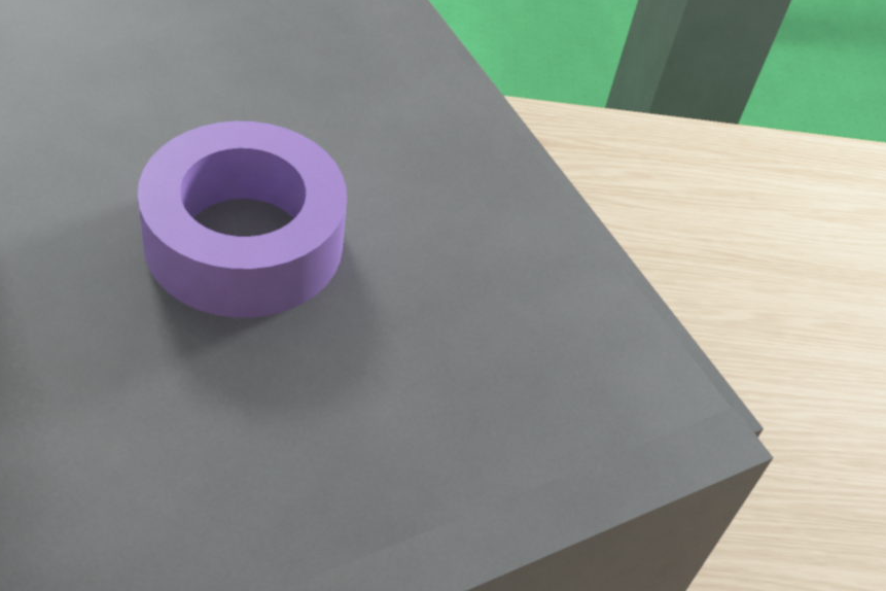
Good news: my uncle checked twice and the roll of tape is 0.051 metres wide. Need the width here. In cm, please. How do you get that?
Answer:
Actual size ≈ 5.1 cm (your figure)
Answer: 5.1 cm
